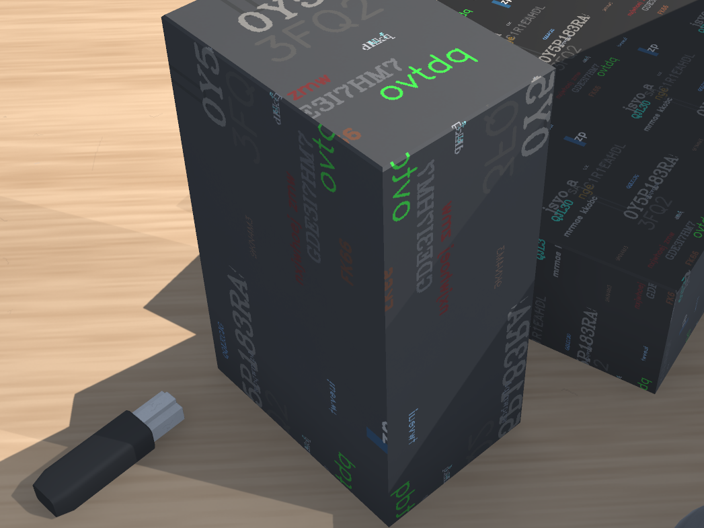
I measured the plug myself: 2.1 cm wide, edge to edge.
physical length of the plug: 7.2 cm
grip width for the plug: 2.1 cm
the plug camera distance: 53.1 cm
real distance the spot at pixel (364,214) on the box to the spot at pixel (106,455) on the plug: 19.9 cm
